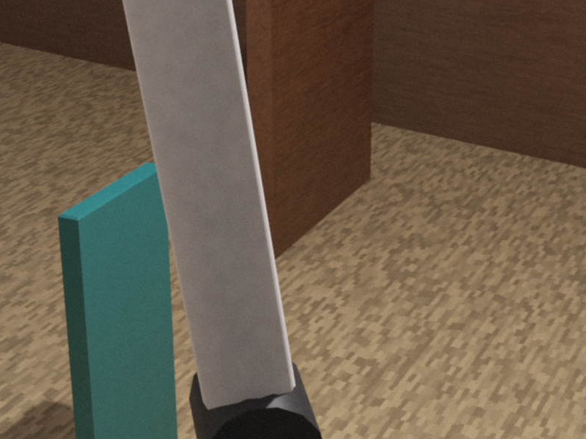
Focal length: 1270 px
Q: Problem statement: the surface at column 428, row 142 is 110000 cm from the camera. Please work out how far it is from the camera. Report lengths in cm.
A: Roughly 463 cm. The 110000 cm figure must have the wrong number or unit.
